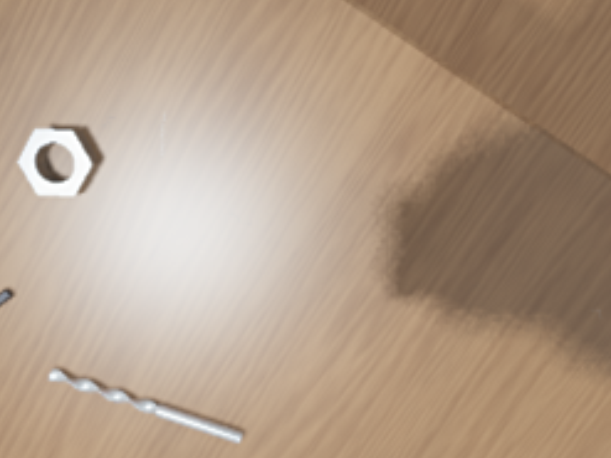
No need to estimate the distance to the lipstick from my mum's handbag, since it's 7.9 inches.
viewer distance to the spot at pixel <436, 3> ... 42.9 inches
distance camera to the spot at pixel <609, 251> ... 8.8 inches
